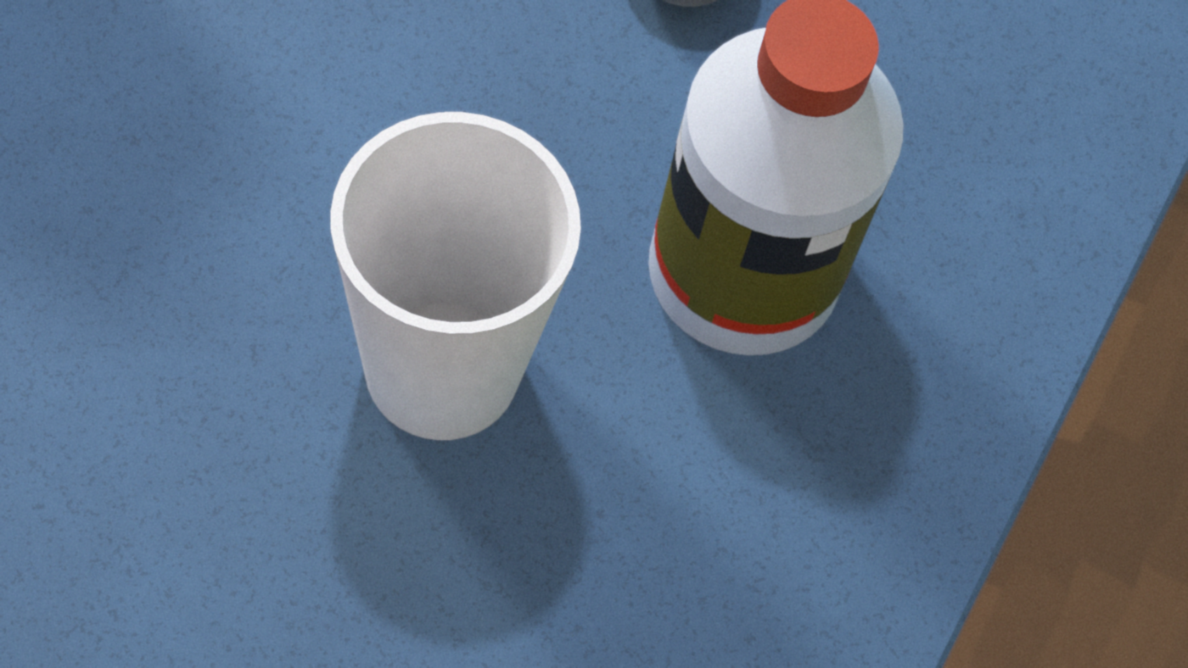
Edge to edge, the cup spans 6.2 centimeters.
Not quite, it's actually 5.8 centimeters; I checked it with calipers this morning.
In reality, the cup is 5.8 centimeters wide.
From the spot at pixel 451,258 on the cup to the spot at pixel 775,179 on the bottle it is 10.3 centimeters.
